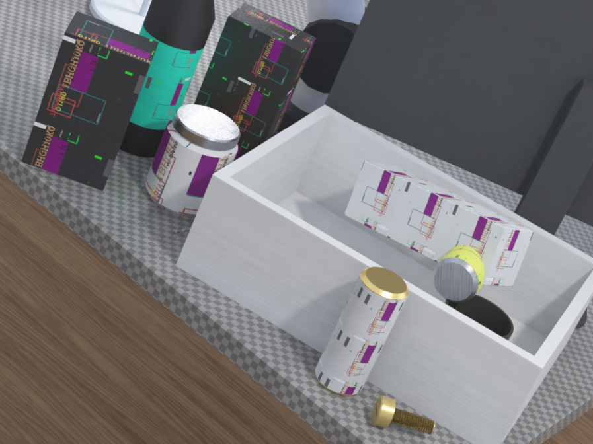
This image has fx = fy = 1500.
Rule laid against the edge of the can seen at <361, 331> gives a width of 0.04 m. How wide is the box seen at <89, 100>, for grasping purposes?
0.07 m
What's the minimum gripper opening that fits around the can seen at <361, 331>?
0.04 m
